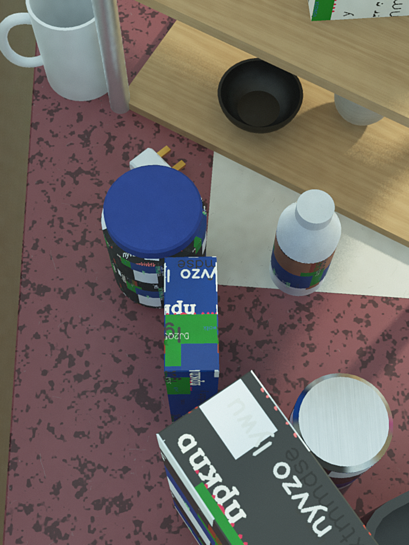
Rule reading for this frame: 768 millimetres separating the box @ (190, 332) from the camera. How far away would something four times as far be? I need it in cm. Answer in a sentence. Going by the figure you gave, it's 307.2 centimetres.
